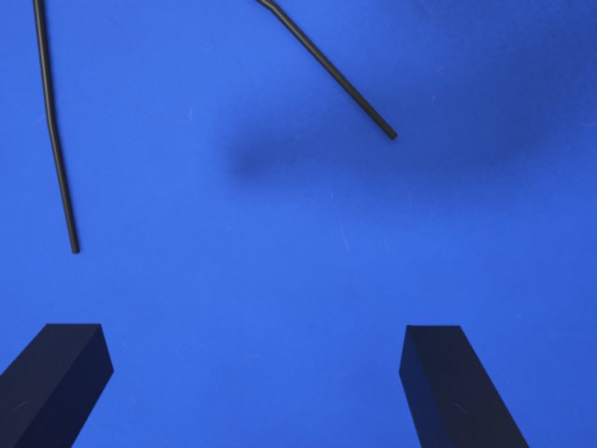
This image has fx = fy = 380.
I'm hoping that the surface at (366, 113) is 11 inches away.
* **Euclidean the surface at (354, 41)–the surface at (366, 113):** 1 inch.
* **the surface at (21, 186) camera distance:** 7 inches.
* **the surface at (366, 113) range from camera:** 7 inches.
